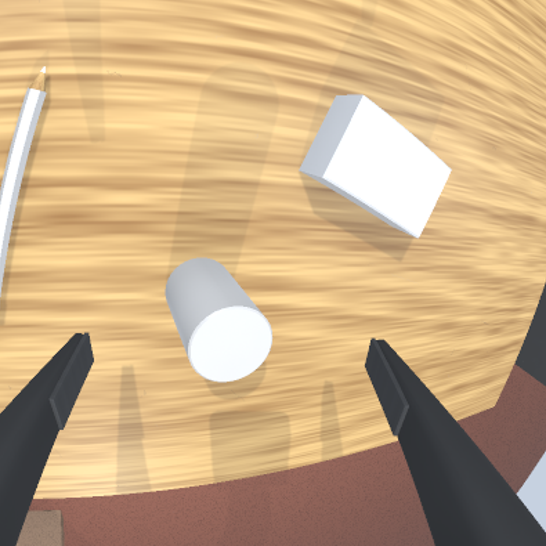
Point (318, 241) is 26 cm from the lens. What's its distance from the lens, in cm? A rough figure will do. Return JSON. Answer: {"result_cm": 26}
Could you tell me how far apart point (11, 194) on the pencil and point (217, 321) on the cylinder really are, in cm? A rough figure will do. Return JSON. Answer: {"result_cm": 12}
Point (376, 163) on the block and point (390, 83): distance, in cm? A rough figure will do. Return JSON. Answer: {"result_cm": 7}
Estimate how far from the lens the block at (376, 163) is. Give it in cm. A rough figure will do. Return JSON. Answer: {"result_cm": 22}
